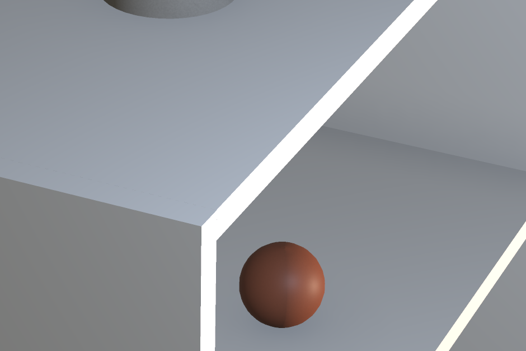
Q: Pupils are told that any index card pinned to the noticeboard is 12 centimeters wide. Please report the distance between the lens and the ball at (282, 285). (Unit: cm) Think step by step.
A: Physical span: about 4.2 cm
Edge pixels: (239, 284), (324, 284)
Apparent span = 324 - 239 = 85 px
Focal length: about 2270 px
Distance from the camera = focal length * physical span / apparent span = 2270 * 4.2 / 85 = 112.2 cm
